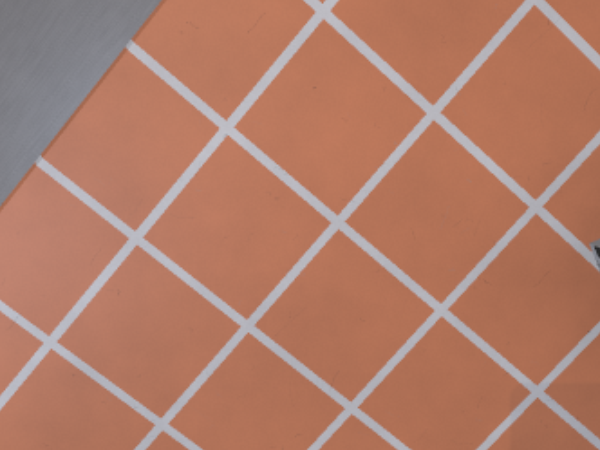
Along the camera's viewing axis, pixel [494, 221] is 230 millimeters out.
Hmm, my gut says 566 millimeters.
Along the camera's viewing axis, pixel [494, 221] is 230 millimeters out.
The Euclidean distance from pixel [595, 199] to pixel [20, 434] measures 258 millimeters.
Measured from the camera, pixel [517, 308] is 235 millimeters away.
